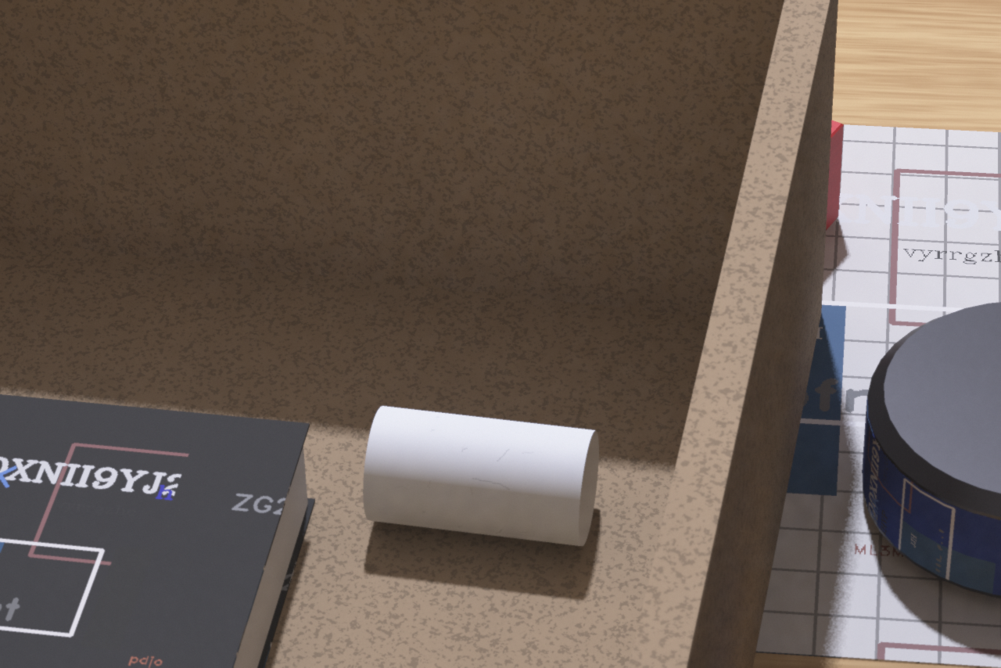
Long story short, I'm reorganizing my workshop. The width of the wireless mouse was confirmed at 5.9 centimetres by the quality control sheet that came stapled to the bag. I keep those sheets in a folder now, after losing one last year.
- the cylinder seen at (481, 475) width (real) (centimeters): 2.9
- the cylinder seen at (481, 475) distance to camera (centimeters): 82.9
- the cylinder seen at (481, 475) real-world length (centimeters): 5.9
